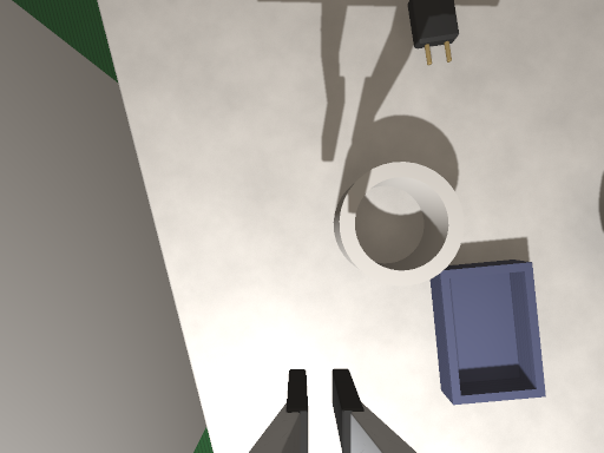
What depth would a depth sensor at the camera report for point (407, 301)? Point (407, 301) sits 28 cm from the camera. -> That's given as 28 cm.
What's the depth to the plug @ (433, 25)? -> 26.8 cm from the camera.
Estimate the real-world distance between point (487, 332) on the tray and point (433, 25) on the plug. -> Straight line: 29.4 cm.
